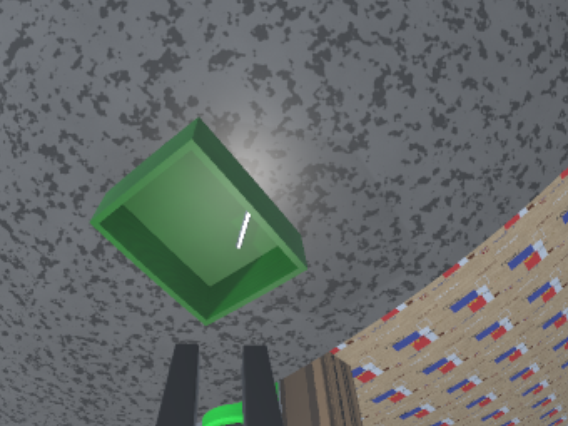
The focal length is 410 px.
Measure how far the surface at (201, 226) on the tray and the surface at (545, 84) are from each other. about 10.9in
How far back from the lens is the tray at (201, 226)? about 11.3in
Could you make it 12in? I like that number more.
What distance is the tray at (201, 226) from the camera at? about 11.3in
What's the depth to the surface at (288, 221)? about 11.5in
